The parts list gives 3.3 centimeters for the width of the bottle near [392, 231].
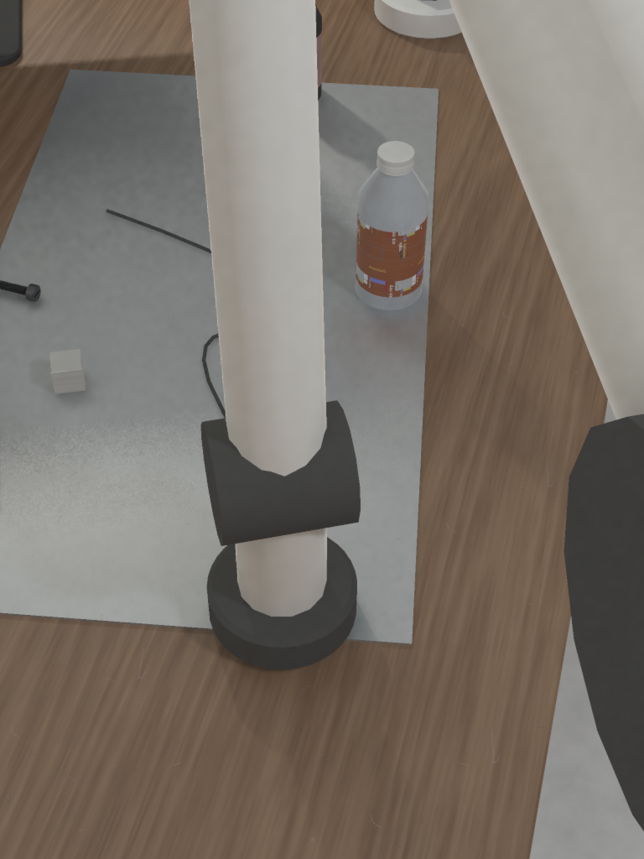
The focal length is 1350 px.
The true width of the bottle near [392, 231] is 3.3 centimeters.
